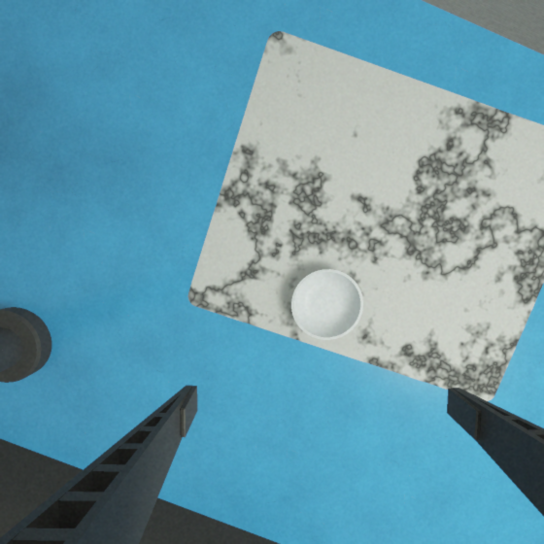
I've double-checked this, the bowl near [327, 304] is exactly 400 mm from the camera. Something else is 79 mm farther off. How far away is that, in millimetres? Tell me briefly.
That comes to 479 mm.
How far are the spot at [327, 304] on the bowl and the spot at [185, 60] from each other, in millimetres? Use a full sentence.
The direct distance between the spot at [327, 304] on the bowl and the spot at [185, 60] works out to 357 mm.
